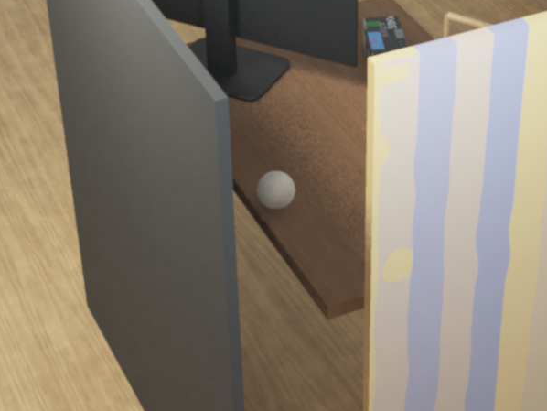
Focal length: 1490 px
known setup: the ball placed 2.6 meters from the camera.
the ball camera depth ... 2.6 meters.
